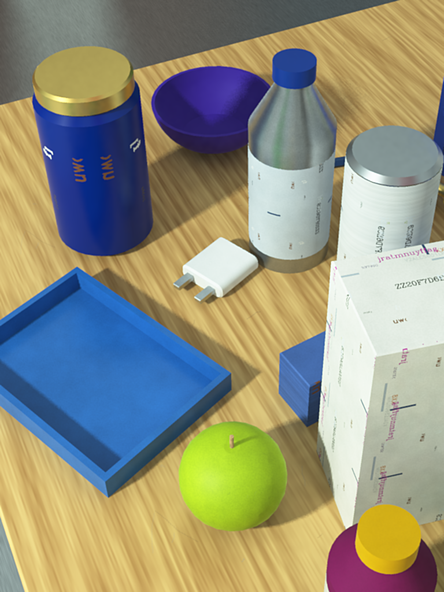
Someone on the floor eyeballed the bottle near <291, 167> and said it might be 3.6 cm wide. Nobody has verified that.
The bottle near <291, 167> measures 6.2 cm across.
